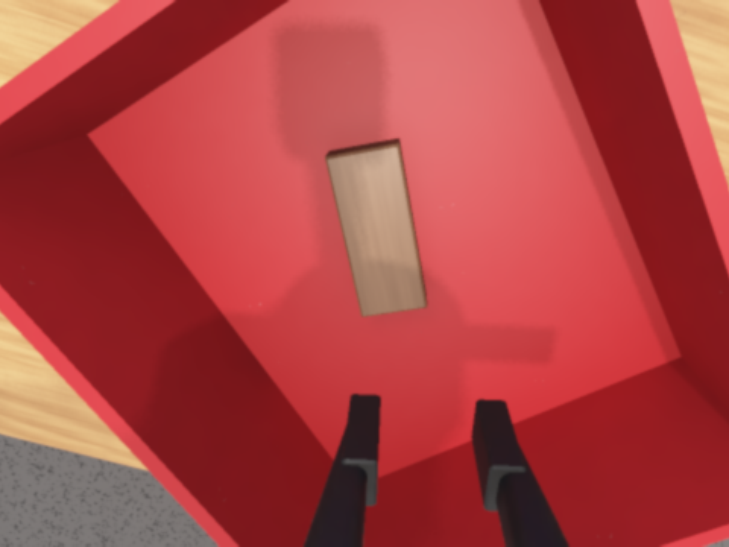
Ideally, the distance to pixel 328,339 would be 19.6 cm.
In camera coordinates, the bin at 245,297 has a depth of 23.6 cm.
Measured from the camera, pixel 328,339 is 24.1 cm away.
